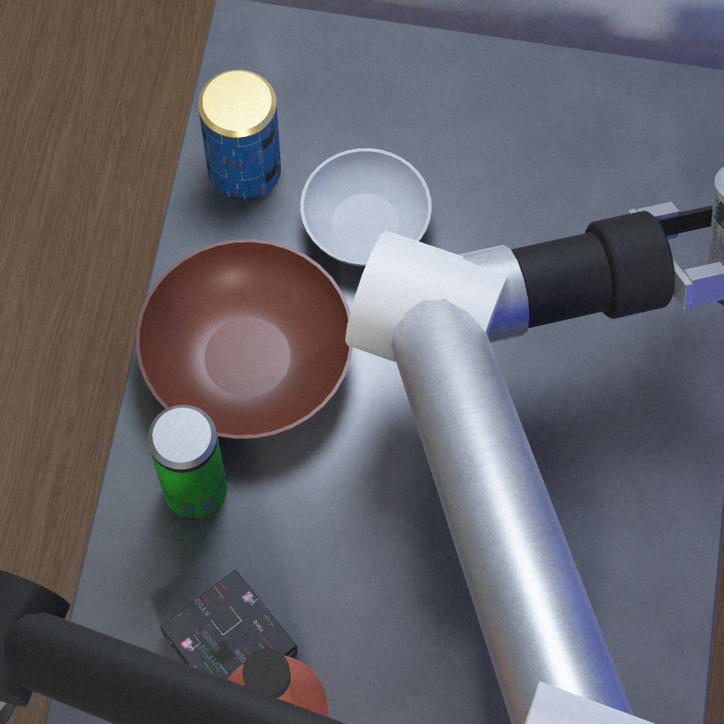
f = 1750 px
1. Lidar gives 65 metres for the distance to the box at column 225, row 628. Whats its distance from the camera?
That 65 metres doesn't fit this picture. I'd estimate 1.39 metres.
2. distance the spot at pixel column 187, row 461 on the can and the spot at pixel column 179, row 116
roughly 1.32 metres
